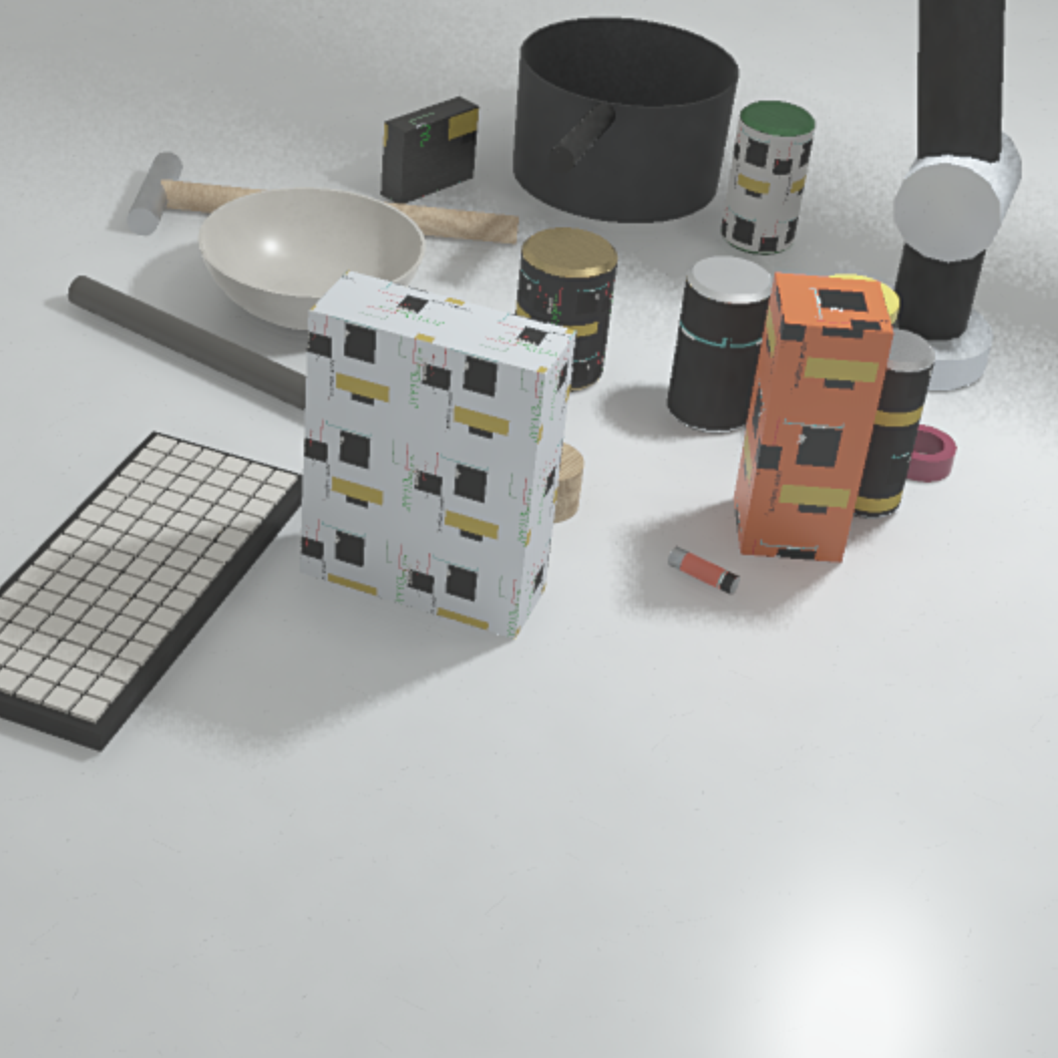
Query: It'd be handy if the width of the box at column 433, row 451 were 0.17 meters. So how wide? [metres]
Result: 0.16
